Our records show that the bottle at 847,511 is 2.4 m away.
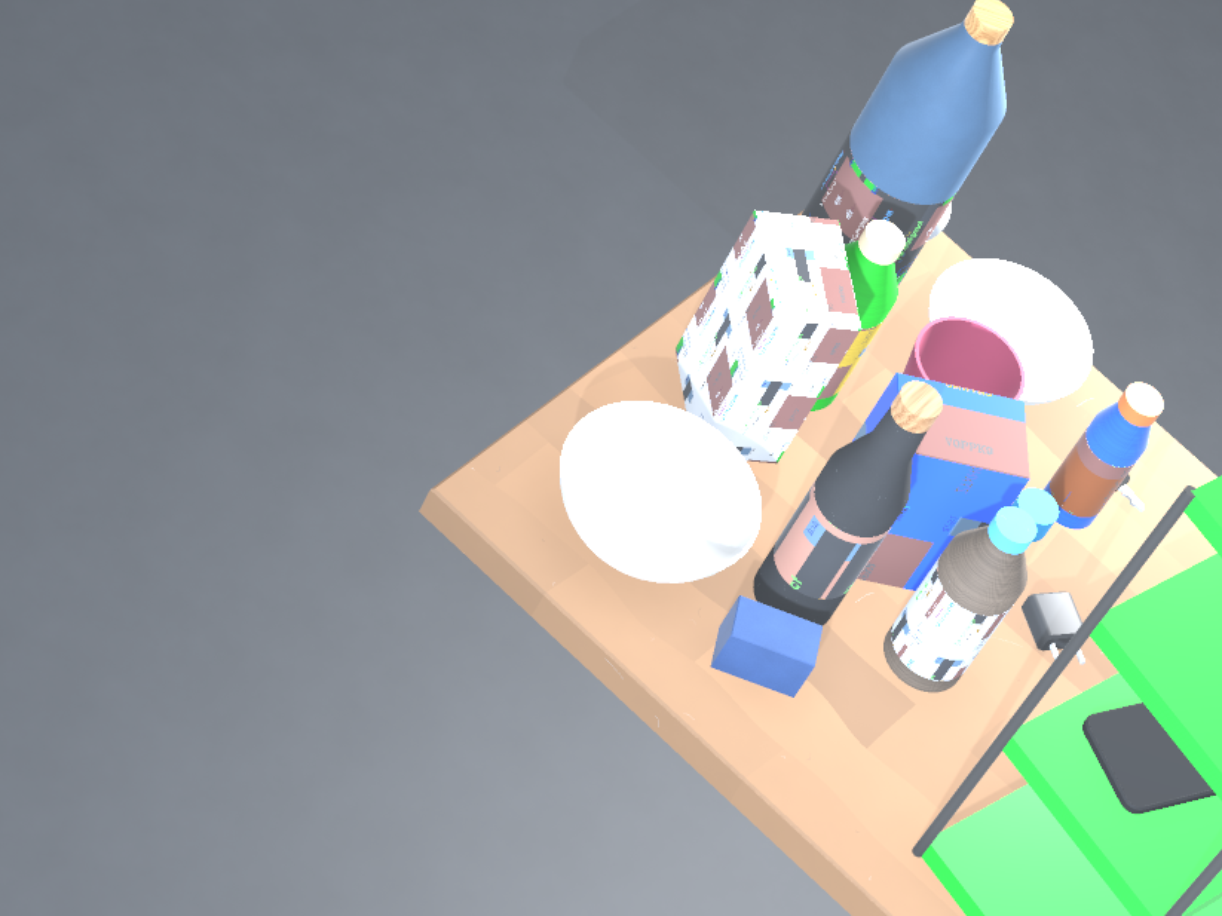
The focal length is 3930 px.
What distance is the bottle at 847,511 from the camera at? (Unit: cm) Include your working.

Depth ≈ 240.0 cm (as stated)
So the depth is 240.0 cm.
